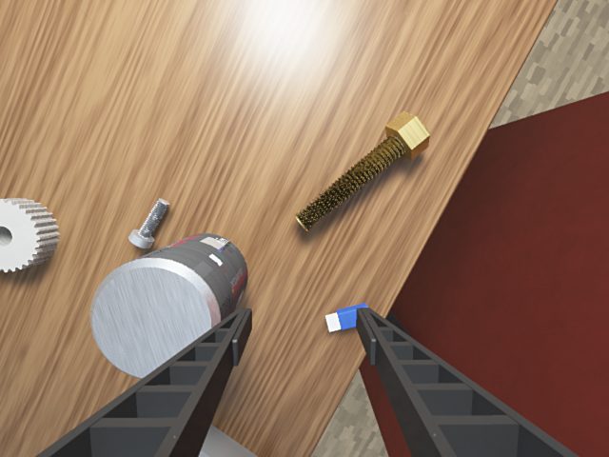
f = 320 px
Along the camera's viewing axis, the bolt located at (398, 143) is 251 millimeters out.
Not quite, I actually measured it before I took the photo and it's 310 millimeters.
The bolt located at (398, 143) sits 310 millimeters from the camera.
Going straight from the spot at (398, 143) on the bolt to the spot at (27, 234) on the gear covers 380 millimeters.
